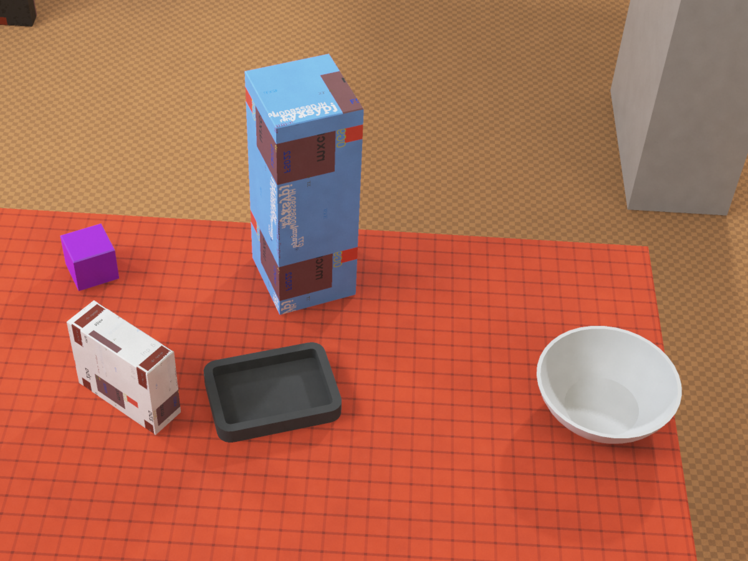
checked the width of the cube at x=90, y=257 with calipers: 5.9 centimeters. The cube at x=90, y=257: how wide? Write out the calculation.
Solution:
Actual size = 5.9 cm (given)
There's nothing to calculate: the width is 5.9 cm.
